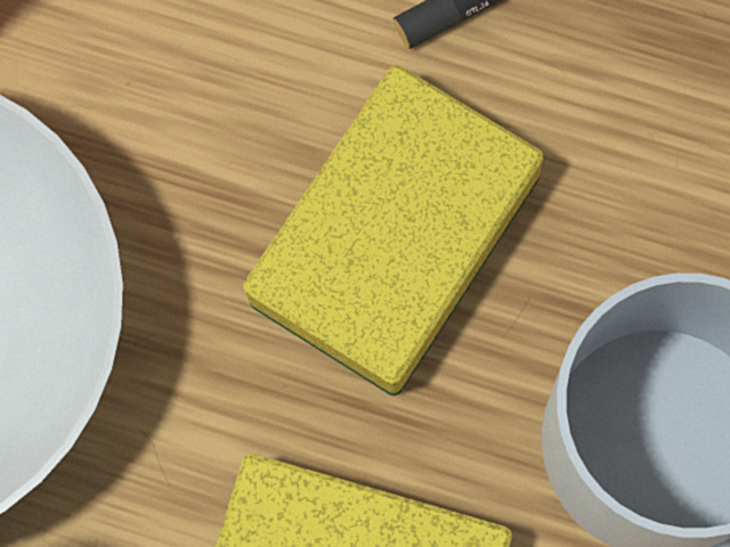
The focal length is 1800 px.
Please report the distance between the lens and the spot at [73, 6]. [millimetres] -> Approximately 734 mm
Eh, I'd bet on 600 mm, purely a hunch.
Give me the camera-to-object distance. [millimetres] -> Approximately 734 mm
